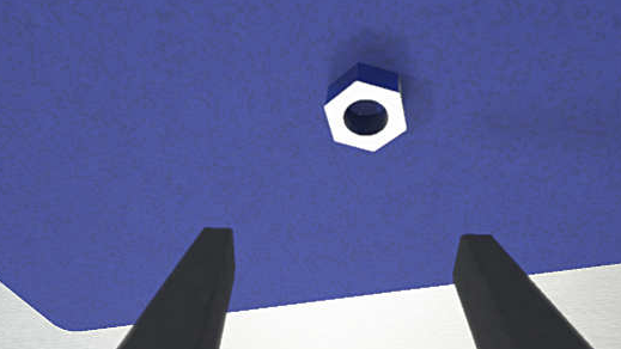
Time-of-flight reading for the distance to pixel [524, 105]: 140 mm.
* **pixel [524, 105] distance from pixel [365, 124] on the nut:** 44 mm
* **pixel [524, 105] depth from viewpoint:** 140 mm
